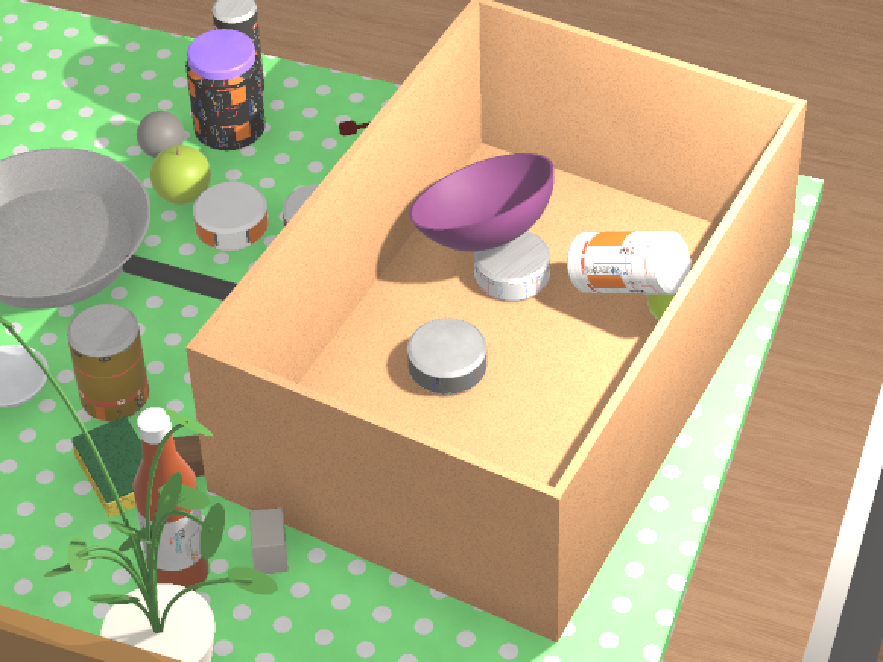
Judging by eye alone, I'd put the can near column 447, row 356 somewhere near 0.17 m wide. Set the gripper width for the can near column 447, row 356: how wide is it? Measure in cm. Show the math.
Depth ≈ 239.3 cm
Edge pixels: (408, 356), (485, 356)
Span in pixels = 485 − 408 = 77 px
Focal length ≈ 2250 px
True span = depth × span in pixels / focal length = 239.3 × 77 / 2250 = 8.2 cm
